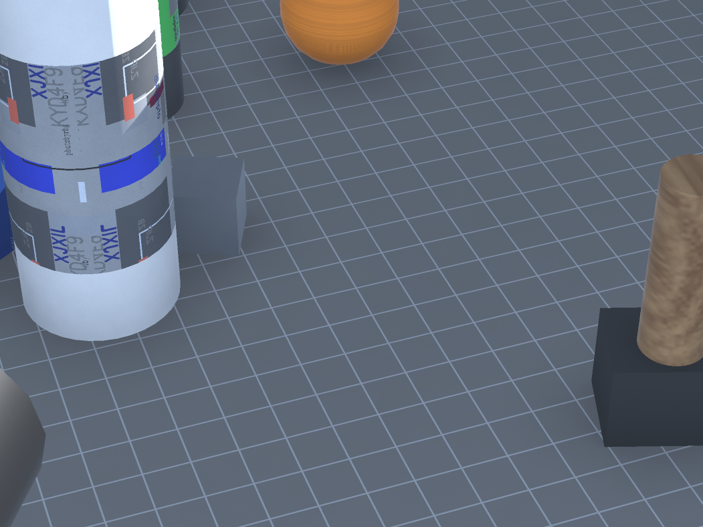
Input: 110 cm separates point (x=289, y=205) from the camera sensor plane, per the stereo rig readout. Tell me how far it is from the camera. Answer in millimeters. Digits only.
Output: 1100
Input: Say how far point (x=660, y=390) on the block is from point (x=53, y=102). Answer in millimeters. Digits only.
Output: 354
